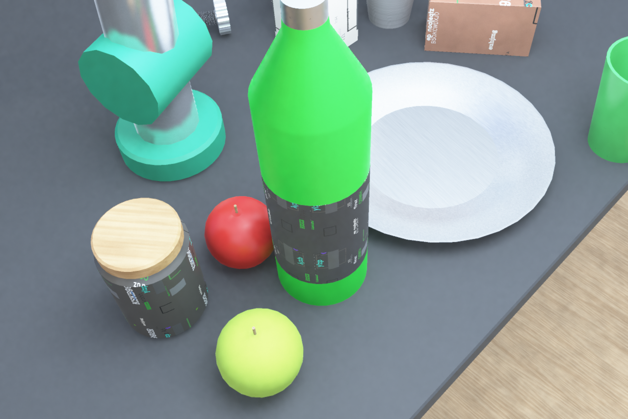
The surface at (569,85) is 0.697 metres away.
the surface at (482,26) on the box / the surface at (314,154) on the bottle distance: 0.385 metres
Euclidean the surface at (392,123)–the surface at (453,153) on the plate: 0.07 metres
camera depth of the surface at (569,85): 0.697 metres
